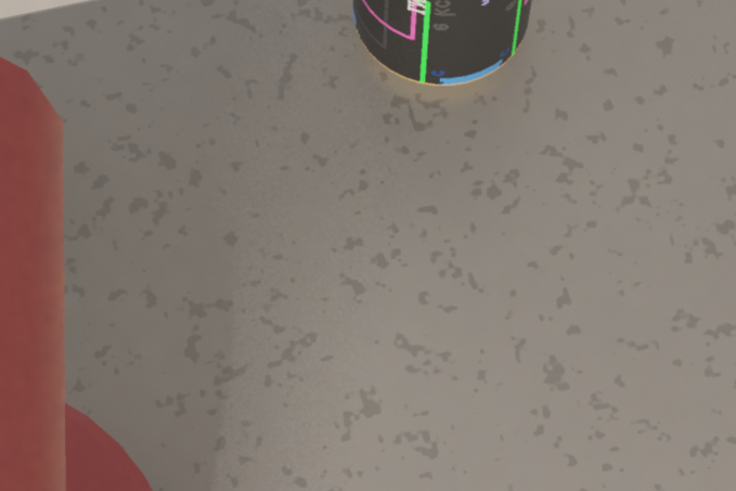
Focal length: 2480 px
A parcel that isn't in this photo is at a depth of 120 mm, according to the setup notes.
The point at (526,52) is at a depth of 744 mm.
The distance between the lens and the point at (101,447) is 649 mm.
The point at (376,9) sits 713 mm from the camera.
